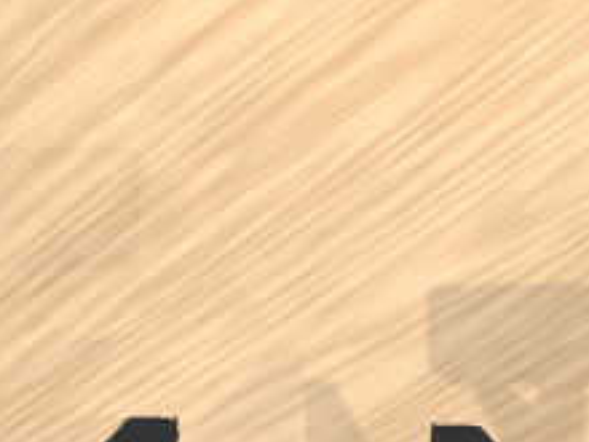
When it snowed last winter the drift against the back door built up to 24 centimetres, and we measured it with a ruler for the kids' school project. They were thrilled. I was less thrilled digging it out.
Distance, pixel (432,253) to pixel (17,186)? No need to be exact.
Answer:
About 12 centimetres.
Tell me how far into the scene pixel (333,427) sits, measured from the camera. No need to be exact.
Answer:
About 25 centimetres.
